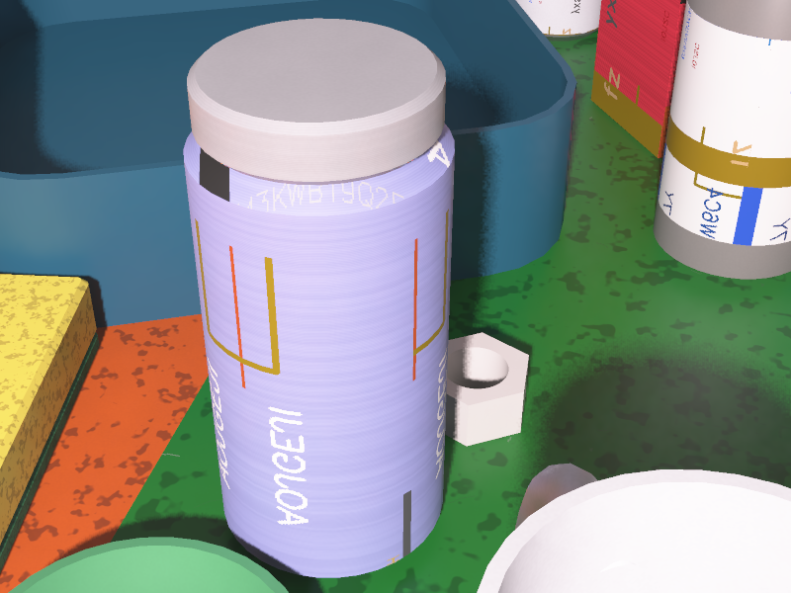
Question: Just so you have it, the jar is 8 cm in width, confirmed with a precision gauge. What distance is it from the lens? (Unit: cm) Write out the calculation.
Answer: Actual size ≈ 8.0 cm (as stated)
Opposite edges: (200, 298), (449, 298)
Apparent size = 449 - 200 = 249 px
Focal length ≈ 1210 px
Distance = focal length × actual size / apparent size = 1210 × 8.0 / 249 = 38.9 cm
